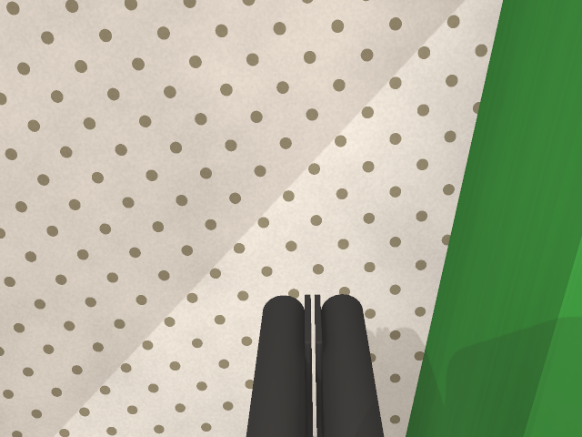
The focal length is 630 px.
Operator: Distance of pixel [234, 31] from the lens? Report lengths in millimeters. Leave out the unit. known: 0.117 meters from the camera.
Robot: 117
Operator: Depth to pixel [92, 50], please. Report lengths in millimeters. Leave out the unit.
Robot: 119
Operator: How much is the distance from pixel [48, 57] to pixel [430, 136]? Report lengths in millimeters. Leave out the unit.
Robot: 74
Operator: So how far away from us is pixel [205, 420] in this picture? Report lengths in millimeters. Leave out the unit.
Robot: 143
